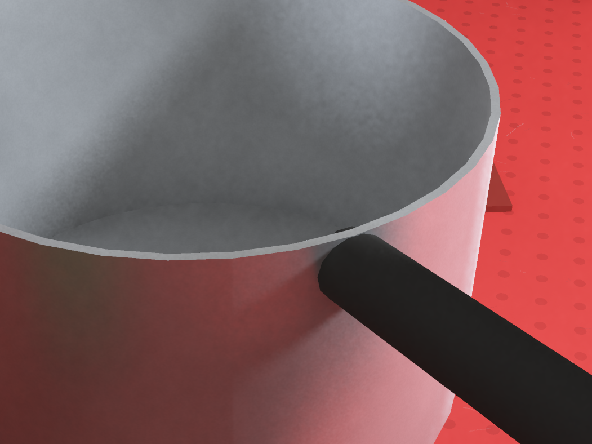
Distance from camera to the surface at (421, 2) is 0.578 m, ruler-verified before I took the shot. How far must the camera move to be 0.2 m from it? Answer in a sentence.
That would be 0.378 m.

